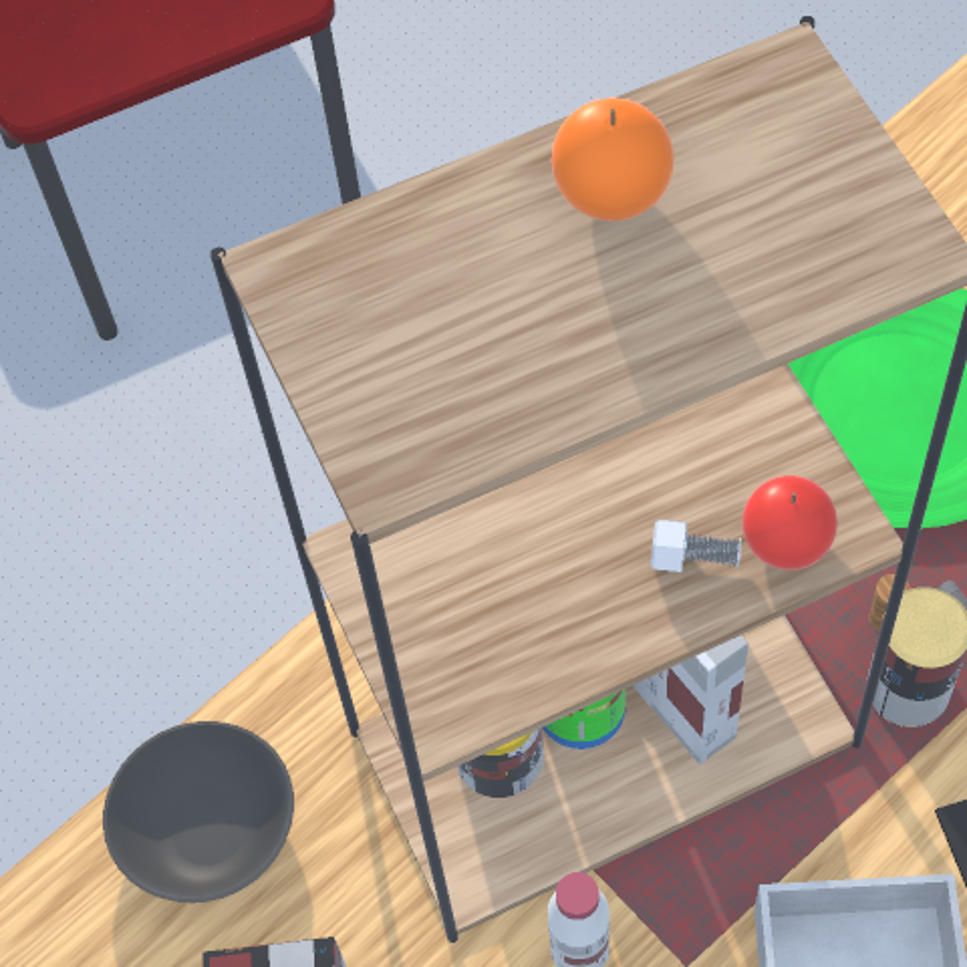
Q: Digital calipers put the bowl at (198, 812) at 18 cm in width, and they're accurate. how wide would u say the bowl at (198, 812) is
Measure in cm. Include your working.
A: Actual span = 18.0 cm, as given
There's nothing to calculate: the width is 18.0 cm.
